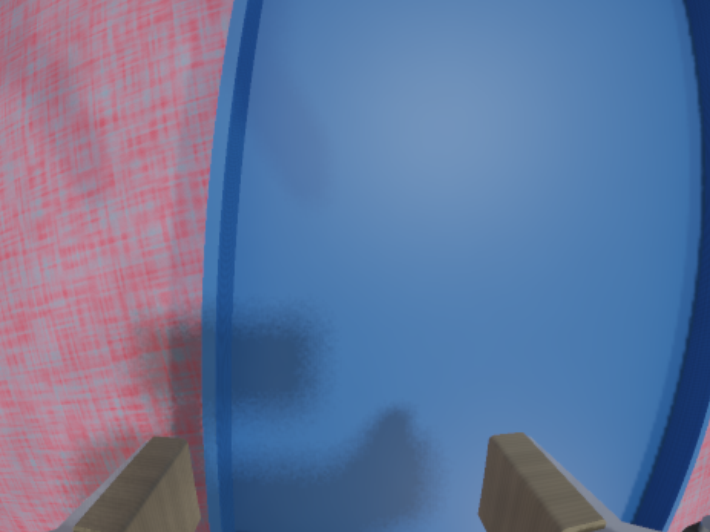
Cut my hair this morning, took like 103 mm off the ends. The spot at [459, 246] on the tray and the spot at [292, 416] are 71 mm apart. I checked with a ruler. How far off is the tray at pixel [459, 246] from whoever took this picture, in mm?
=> 120 mm
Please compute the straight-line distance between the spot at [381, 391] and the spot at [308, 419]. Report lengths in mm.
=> 24 mm
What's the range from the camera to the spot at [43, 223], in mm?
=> 117 mm
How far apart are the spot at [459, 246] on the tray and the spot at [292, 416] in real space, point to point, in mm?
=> 71 mm
